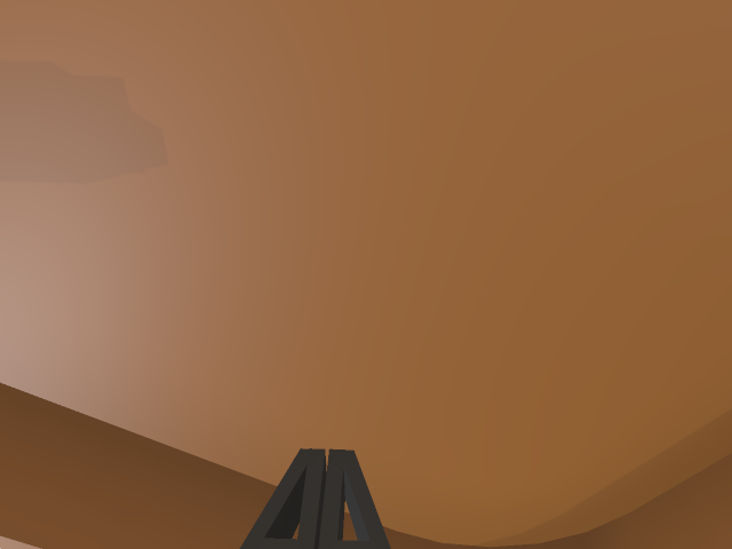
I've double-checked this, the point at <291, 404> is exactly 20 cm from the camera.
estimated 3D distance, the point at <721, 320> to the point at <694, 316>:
0.6 cm
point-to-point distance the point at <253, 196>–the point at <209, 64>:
2.8 cm
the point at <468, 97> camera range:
14 cm
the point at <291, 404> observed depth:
20 cm
